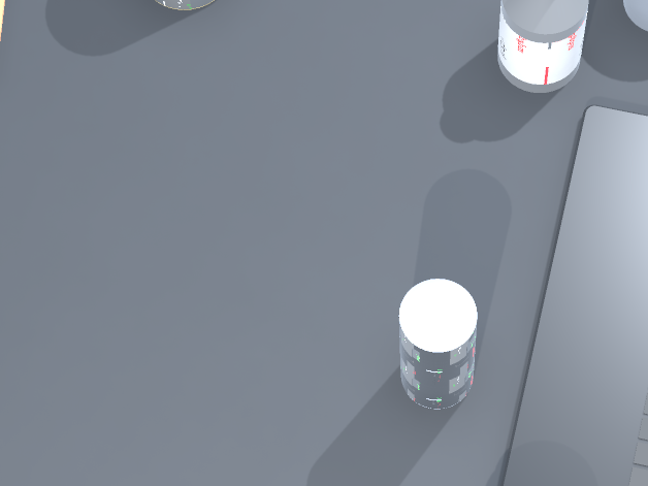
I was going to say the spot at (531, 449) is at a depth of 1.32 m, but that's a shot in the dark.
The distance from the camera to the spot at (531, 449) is 1.58 m.
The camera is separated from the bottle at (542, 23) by 1.6 m.
